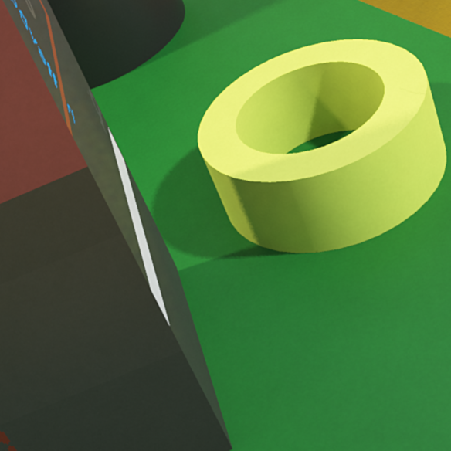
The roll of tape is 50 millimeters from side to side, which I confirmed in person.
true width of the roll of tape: 50 millimeters
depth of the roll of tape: 205 millimeters
